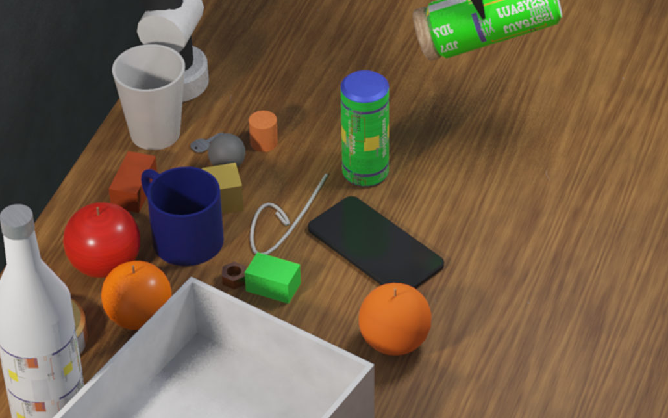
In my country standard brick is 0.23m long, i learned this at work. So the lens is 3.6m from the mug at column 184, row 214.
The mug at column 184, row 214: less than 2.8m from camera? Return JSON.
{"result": false}
